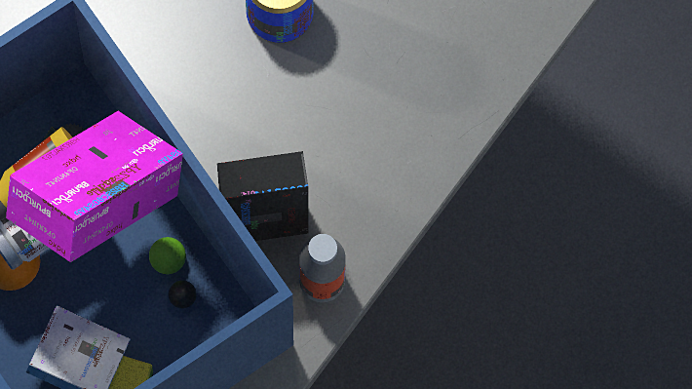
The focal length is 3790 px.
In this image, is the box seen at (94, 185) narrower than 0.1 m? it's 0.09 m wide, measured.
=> Yes.
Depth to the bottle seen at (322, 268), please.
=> The camera is 3.33 m from the bottle seen at (322, 268).
